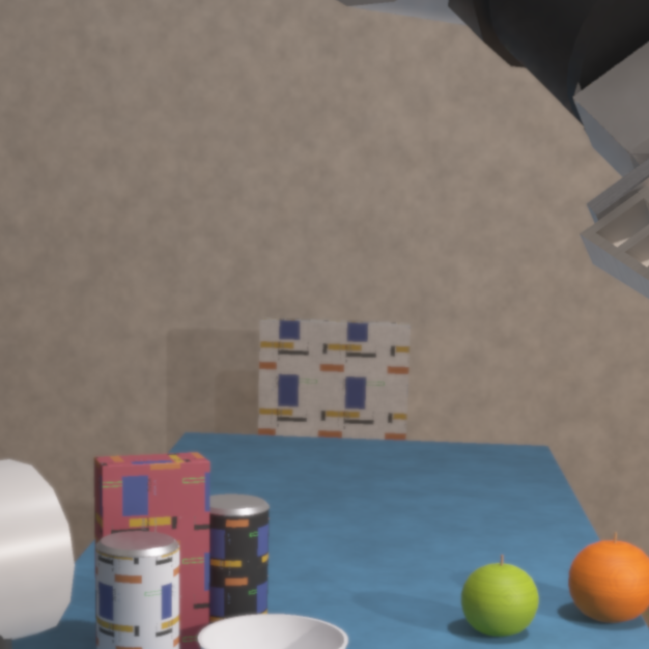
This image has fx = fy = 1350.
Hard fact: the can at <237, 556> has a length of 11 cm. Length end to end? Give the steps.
Real size ~ 11.0 cm (given)
So the length is 11.0 cm.
